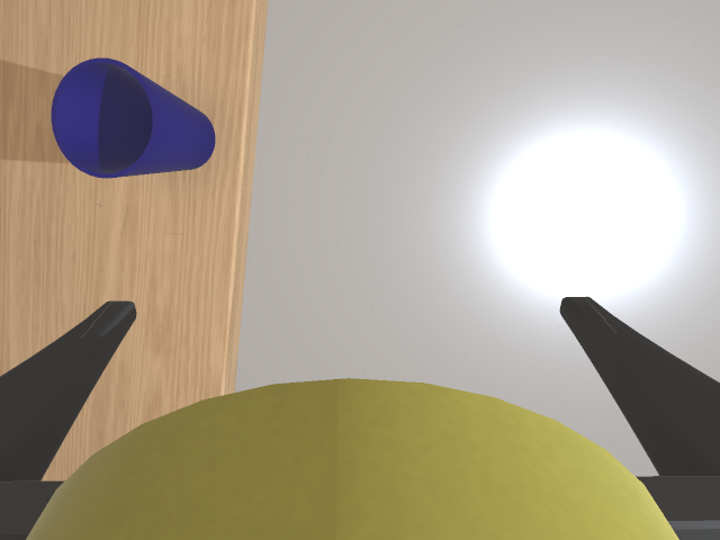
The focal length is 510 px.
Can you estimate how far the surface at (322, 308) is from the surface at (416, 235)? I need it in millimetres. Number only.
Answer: 296
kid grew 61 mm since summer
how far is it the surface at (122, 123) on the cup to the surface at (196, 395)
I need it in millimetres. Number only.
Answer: 234
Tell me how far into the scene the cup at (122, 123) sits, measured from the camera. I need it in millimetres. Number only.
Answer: 372
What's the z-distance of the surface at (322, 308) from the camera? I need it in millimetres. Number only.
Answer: 1277
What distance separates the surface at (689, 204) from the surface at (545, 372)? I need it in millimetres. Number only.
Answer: 482
